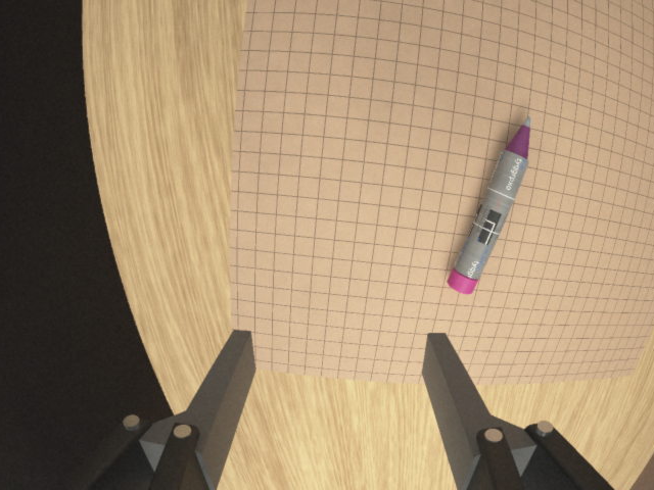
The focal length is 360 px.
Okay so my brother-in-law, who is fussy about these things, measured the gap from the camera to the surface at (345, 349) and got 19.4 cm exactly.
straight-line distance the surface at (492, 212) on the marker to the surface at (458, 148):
3.4 cm
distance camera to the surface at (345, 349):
19.4 cm
